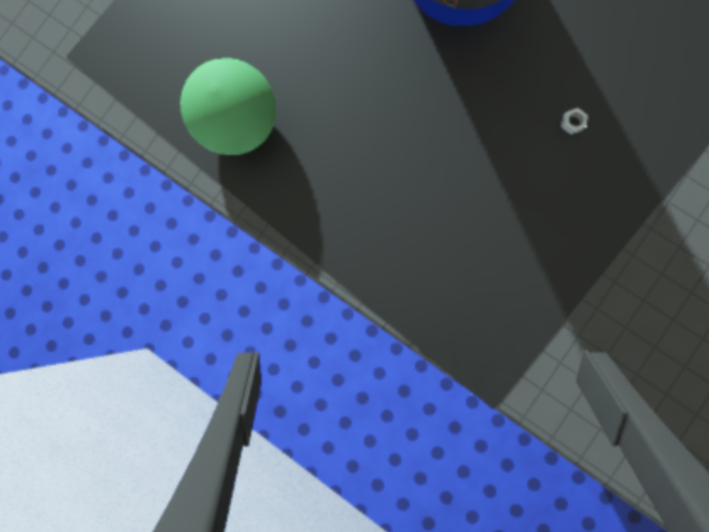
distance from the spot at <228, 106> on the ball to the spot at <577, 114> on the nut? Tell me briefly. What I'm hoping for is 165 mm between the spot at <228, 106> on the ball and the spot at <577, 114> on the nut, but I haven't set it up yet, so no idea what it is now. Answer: Looks like 160 mm.
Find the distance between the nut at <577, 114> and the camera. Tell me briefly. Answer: Around 251 mm.
